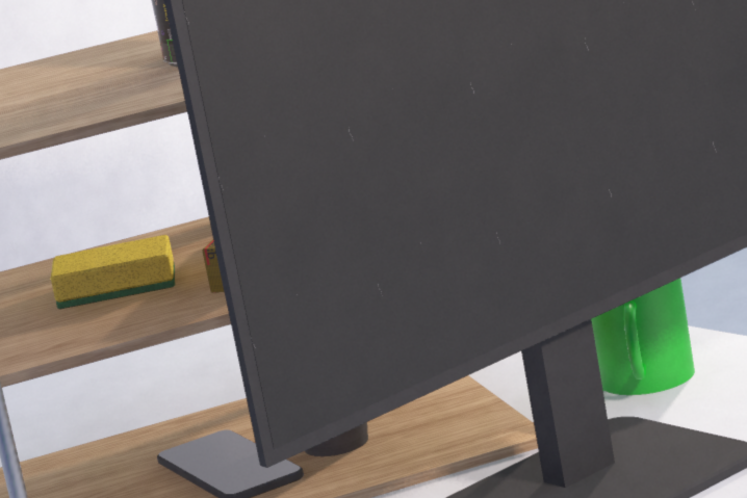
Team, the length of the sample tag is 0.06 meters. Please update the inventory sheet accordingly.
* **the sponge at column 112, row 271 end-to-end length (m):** 0.1
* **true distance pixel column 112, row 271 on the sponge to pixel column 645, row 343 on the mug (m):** 0.46
